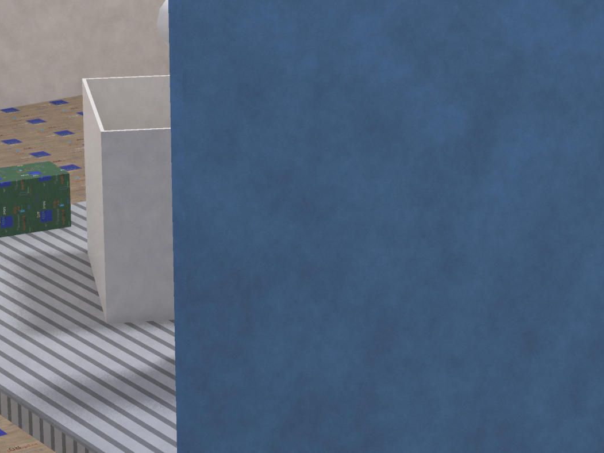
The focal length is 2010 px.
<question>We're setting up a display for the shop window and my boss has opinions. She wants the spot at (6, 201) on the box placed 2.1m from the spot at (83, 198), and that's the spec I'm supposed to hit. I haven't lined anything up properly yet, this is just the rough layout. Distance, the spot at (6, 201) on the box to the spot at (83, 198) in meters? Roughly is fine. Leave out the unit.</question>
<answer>2.8</answer>
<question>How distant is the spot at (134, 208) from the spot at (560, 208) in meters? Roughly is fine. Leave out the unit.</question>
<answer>0.5</answer>
